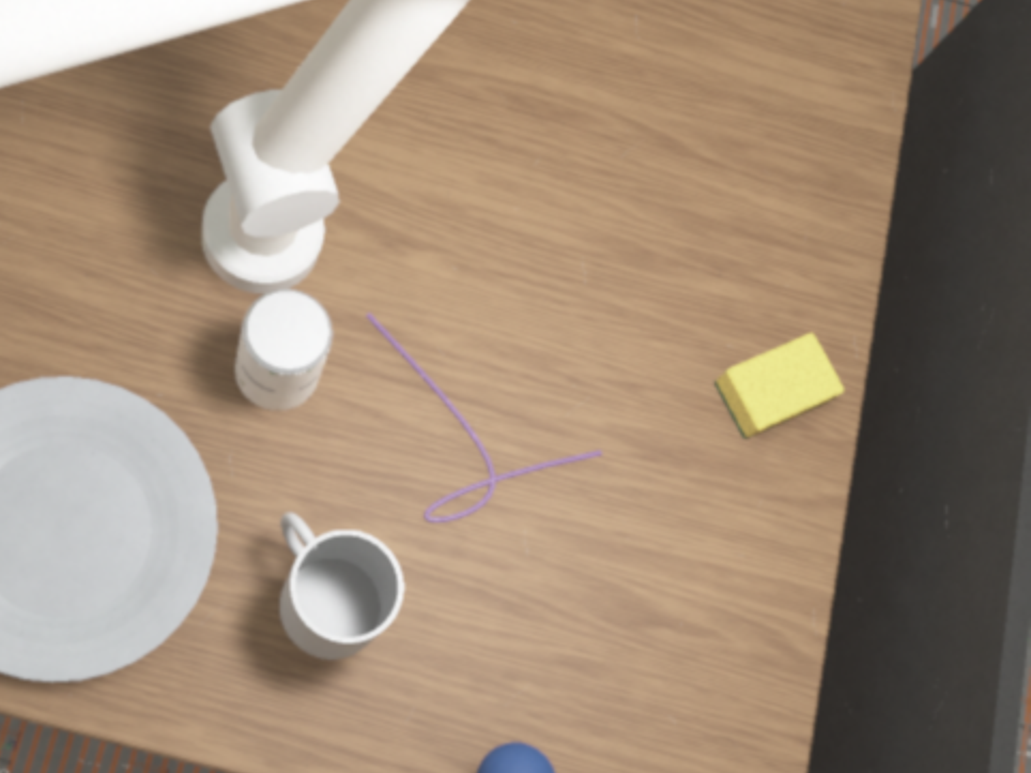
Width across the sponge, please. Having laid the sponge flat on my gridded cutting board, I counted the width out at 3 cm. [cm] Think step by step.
Actual span: about 3.0 cm, as given
No estimate is needed, so the answer is 3.0 cm.
